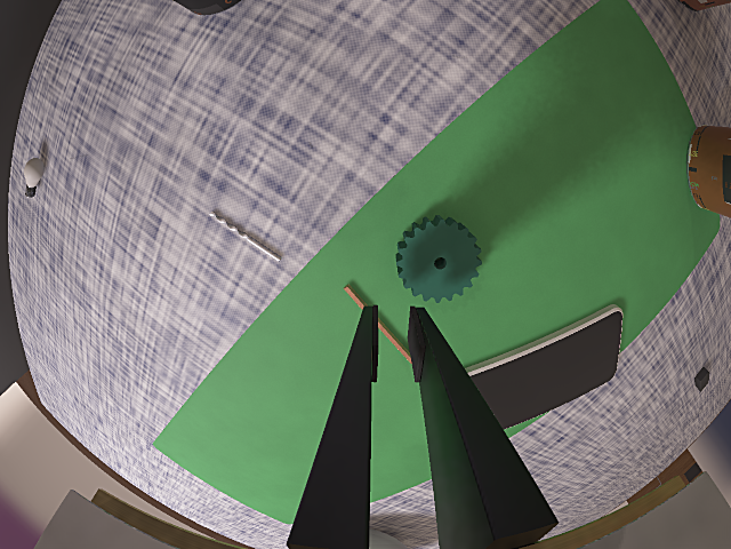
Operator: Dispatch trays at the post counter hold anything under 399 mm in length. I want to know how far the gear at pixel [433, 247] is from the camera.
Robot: 139 mm
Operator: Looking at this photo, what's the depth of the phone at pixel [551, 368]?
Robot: 169 mm
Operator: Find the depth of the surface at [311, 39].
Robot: 115 mm
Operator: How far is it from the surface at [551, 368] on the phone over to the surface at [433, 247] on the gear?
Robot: 126 mm
